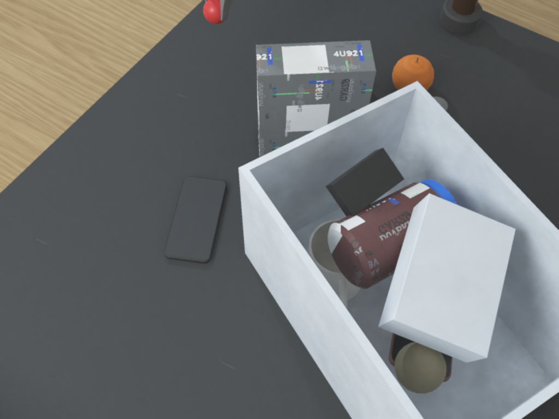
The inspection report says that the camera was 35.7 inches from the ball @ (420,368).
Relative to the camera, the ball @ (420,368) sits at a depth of 35.7 inches.
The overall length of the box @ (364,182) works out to 4.4 inches.
